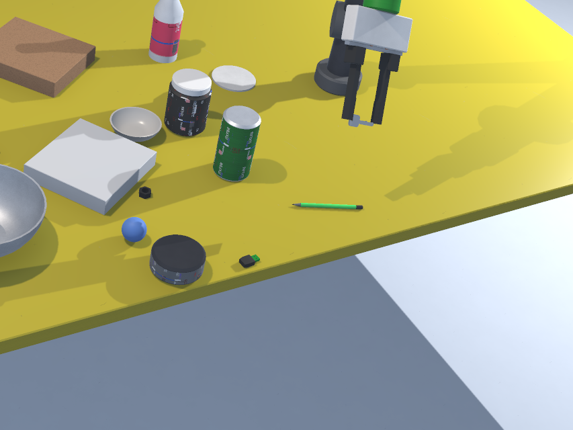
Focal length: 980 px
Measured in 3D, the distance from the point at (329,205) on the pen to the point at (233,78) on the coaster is 41 centimeters.
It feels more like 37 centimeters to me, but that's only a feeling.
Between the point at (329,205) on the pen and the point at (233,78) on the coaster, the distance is 41 centimeters.
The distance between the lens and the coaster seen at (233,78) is 198 centimeters.
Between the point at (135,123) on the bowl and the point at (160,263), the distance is 40 centimeters.
